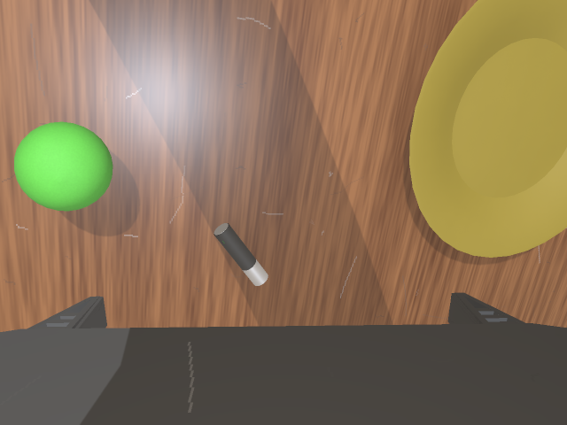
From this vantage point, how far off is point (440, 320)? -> Approx. 339 mm
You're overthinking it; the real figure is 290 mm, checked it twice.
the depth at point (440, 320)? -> 290 mm
